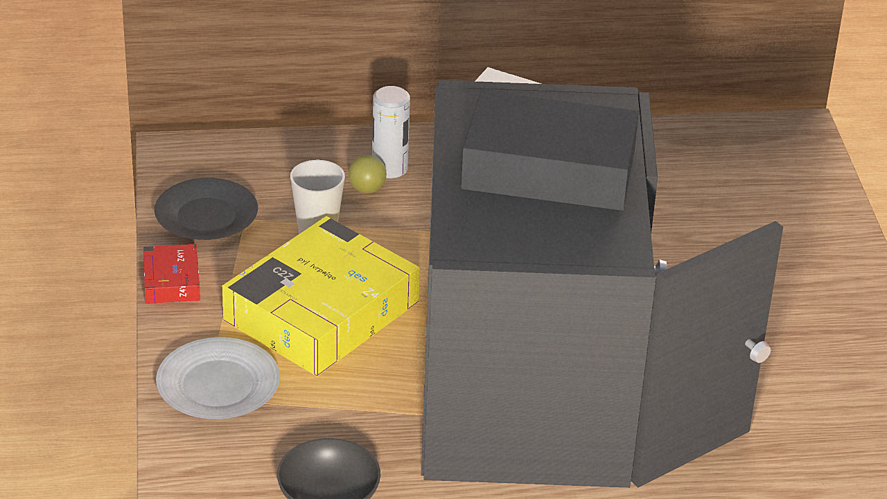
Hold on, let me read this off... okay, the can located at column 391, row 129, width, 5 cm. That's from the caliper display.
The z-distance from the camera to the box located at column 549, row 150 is 249 cm.
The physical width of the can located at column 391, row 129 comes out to 5 cm.
